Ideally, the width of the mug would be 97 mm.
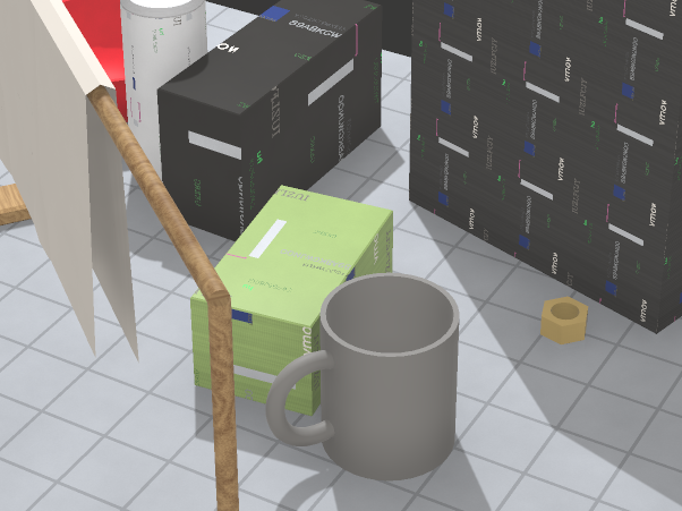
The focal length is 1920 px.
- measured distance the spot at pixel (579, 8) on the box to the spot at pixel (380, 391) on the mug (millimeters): 244
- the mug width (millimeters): 93
